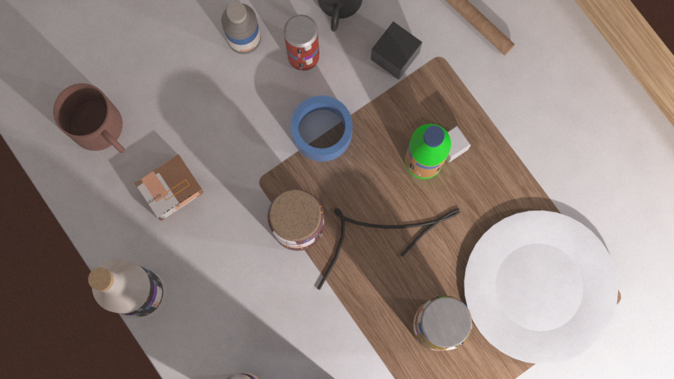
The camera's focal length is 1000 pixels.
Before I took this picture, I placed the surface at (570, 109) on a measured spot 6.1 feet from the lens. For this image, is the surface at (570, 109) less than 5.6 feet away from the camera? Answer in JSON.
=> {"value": false}
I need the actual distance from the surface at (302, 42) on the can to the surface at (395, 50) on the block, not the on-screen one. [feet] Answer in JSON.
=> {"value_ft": 0.6}
